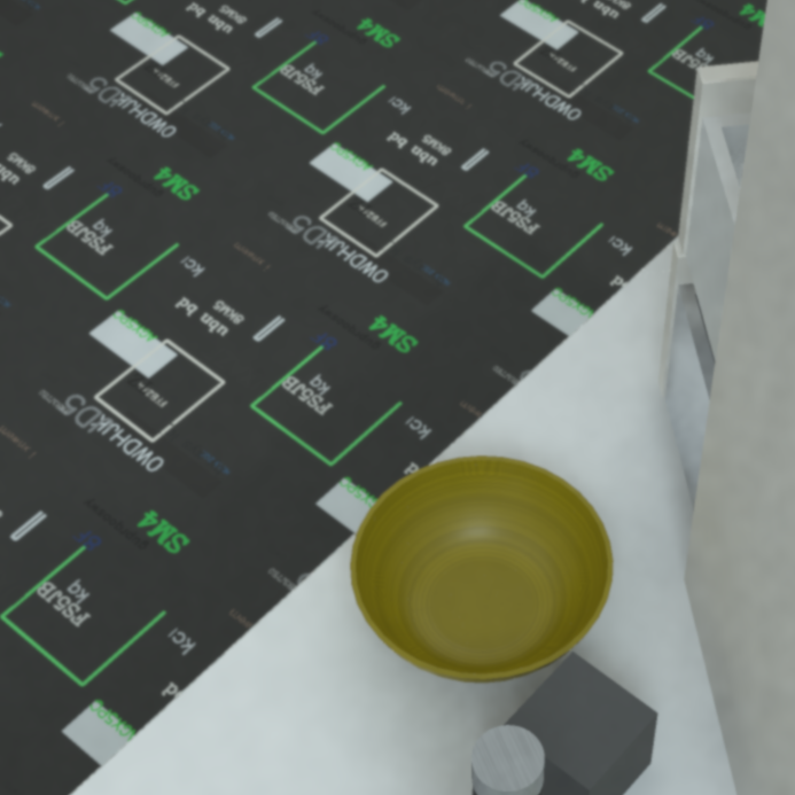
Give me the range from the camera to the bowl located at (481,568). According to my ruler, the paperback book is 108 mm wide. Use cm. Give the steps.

Real span ~ 13.6 cm
Opposite edges: (396, 652), (566, 482)
Apparent span = sqrt((566 - 396)**2 + (652 - 482)**2) = 240 px
Focal length ~ 1990 px
Depth = focal length * real span / apparent span = 1990 * 13.6 / 240 = 112.8 cm
